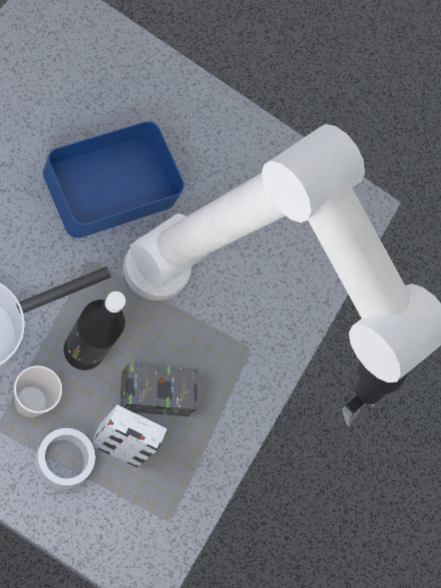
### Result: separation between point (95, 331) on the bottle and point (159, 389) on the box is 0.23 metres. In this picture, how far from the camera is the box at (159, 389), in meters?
2.37 meters

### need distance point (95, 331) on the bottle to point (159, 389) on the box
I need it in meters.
0.23 meters

